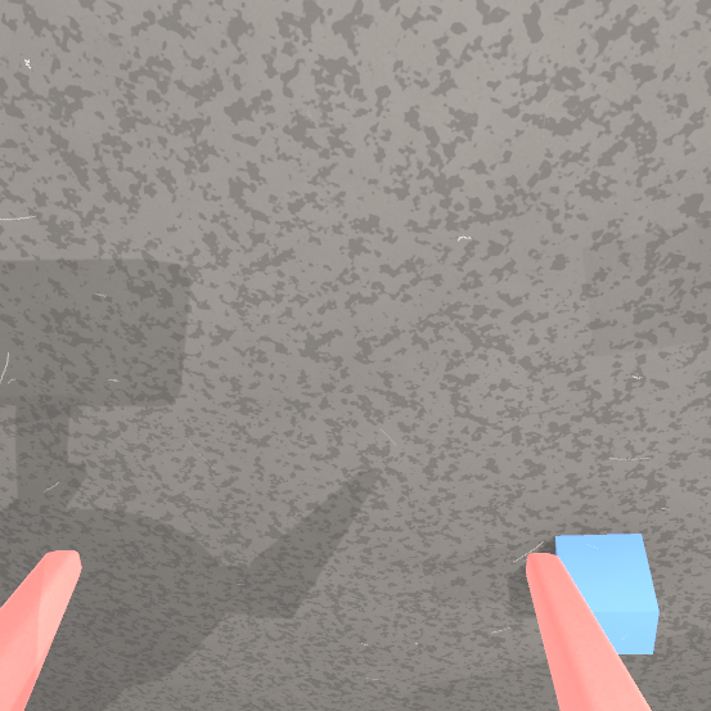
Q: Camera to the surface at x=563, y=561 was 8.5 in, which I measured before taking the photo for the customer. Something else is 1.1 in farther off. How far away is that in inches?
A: 9.6 in
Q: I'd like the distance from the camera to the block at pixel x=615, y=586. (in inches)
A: 8.1 in
